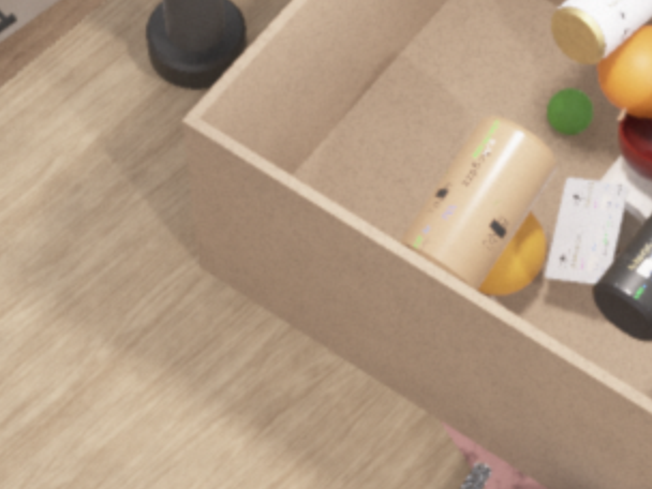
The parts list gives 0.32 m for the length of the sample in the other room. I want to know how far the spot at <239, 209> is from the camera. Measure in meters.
2.73 m
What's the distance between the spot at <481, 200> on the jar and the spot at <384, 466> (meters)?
0.23 m
